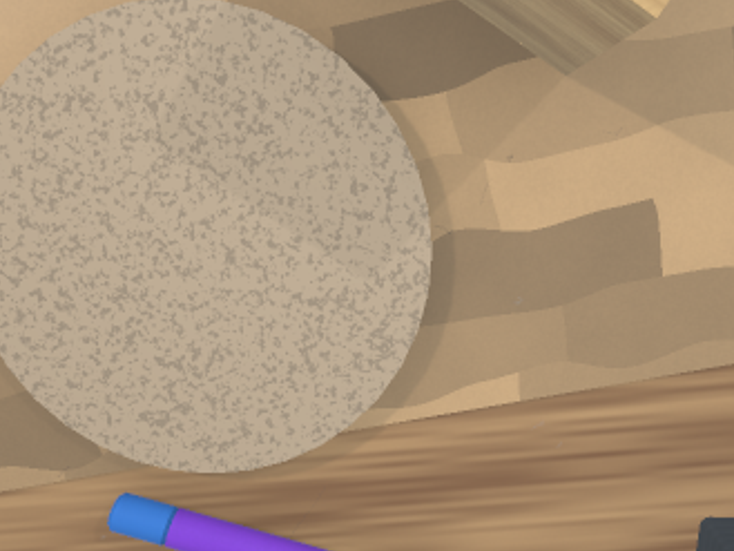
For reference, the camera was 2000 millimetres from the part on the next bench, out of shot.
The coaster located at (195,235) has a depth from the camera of 135 millimetres.
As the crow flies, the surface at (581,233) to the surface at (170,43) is 90 millimetres.
